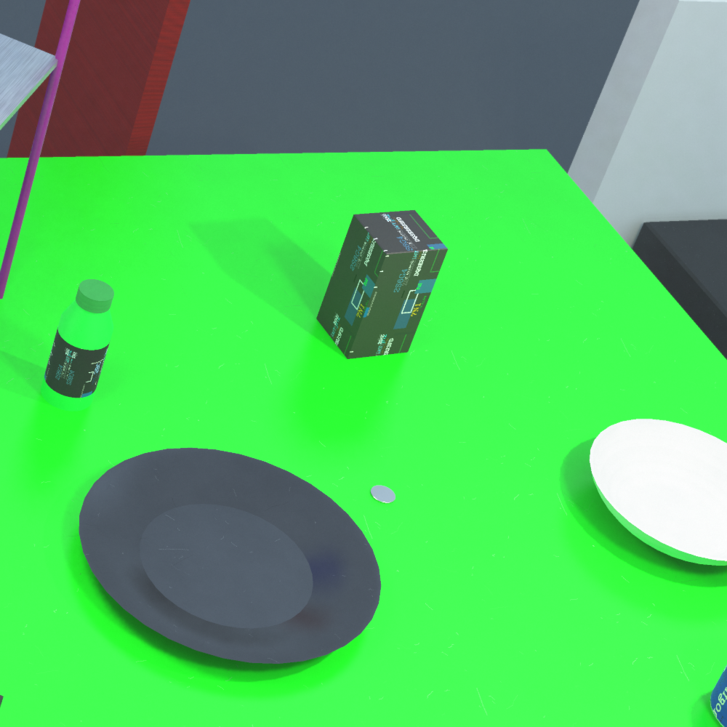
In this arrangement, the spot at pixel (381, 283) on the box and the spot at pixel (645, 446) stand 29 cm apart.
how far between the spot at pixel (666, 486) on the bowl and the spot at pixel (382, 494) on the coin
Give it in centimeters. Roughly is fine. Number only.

29

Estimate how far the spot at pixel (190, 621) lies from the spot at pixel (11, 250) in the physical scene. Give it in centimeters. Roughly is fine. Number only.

42

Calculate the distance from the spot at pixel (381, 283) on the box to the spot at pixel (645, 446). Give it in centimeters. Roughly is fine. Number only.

29

